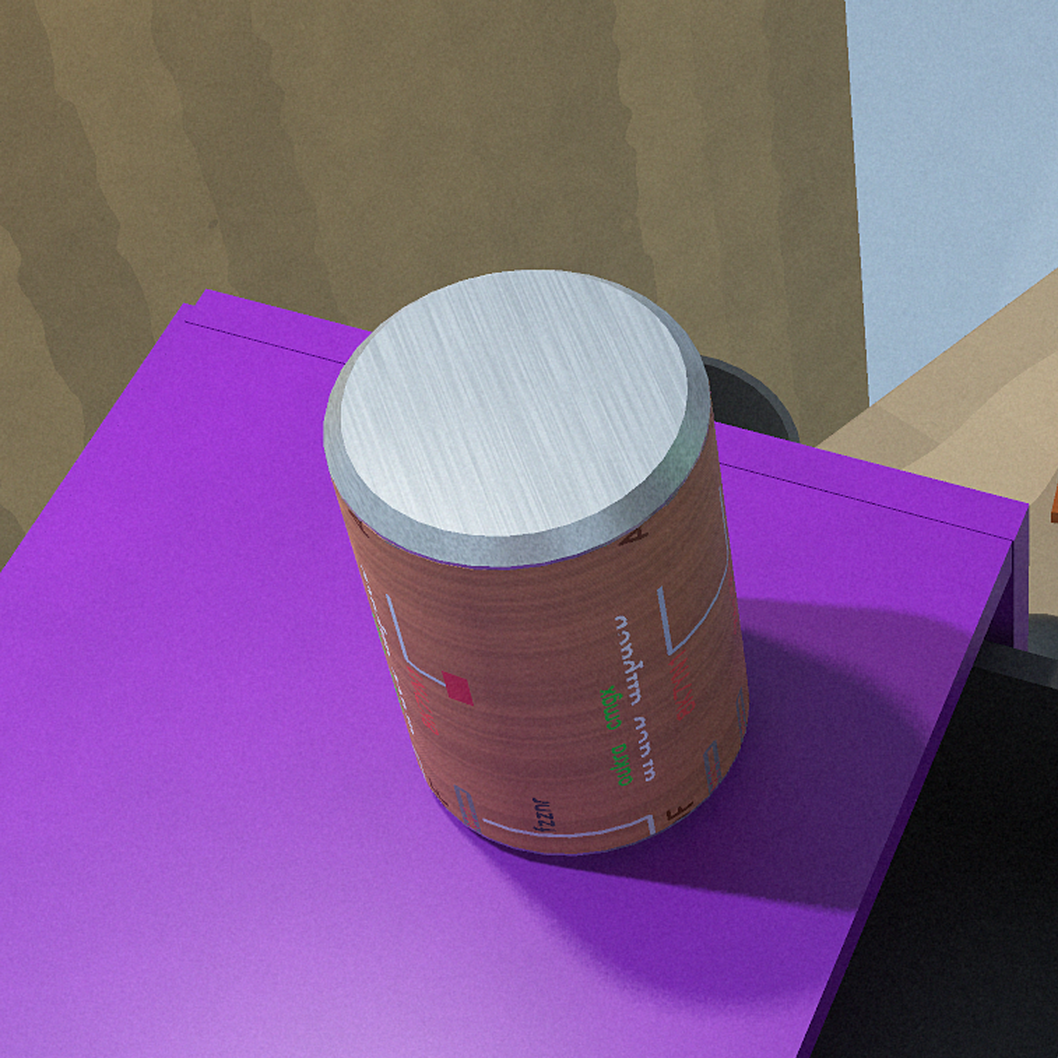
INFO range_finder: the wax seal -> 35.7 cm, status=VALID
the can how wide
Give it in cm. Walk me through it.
Distance from the camera ≈ 55.4 cm
Endpoints: (363, 586), (729, 539)
Apparent size = √((729 - 363)² + (586 - 539)²) = 369 px
Focal length ≈ 2840 px
Real size = distance from the camera × apparent size / focal length = 55.4 × 369 / 2840 = 7.2 cm
